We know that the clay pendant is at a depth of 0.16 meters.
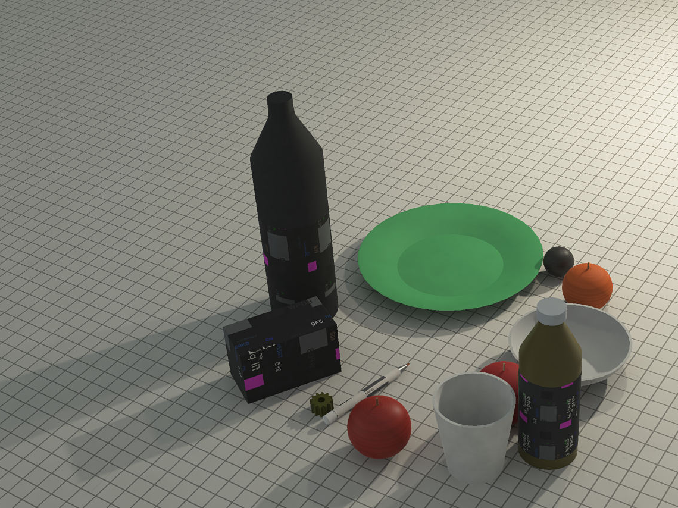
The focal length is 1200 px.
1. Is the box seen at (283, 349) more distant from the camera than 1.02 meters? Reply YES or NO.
YES
